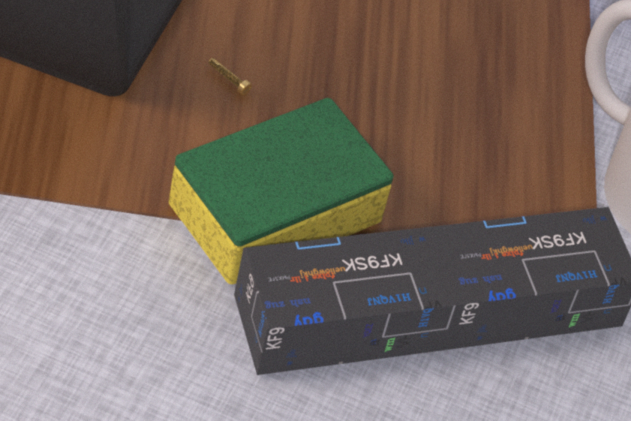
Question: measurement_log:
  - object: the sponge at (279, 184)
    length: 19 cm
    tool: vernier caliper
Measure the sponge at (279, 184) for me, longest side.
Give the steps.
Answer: Actual size = 19.0 cm (as stated)
So the length is 19.0 cm.
